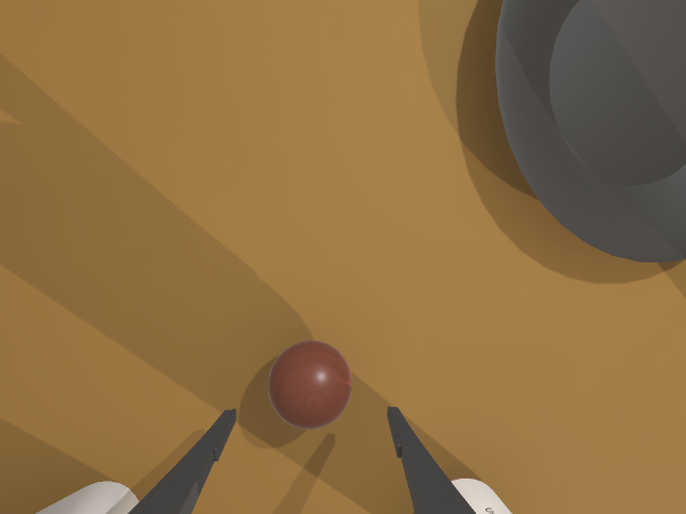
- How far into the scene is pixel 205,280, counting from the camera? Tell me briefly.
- Looks like 179 mm.
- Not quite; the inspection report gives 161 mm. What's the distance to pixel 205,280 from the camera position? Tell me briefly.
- 161 mm.
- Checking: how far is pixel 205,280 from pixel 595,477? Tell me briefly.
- 242 mm
